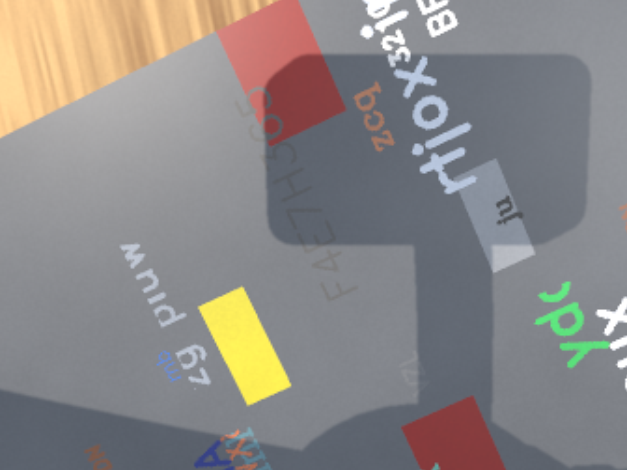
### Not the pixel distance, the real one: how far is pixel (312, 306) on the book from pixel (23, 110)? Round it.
about 0.07 m

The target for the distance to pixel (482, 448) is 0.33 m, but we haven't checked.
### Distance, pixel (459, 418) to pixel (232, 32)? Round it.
about 0.09 m

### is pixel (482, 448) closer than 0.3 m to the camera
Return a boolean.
true

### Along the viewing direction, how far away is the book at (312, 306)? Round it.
about 0.18 m

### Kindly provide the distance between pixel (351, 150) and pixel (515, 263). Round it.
about 0.04 m

